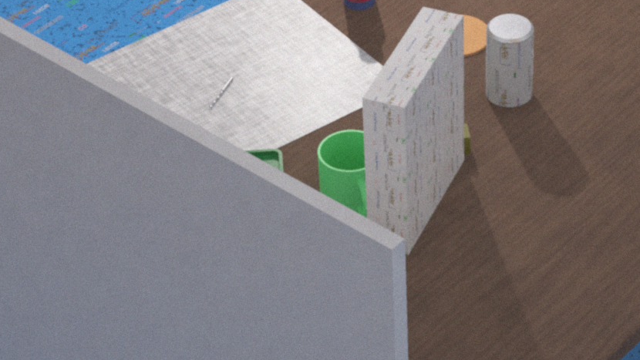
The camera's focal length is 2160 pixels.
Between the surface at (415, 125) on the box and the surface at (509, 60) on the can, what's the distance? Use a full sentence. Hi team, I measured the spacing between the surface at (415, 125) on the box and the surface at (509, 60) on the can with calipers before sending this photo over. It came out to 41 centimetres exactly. The distance from the surface at (415, 125) on the box to the surface at (509, 60) on the can is 41 centimetres.
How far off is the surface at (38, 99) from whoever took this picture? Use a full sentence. In camera coordinates, the surface at (38, 99) has a depth of 318 centimetres.
